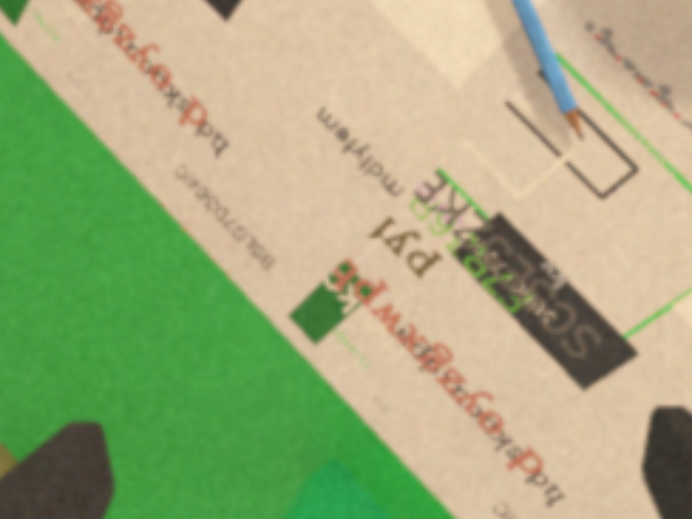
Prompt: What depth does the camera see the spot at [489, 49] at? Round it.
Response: 28 cm

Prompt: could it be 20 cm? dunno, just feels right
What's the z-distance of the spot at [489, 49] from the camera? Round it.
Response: 28 cm

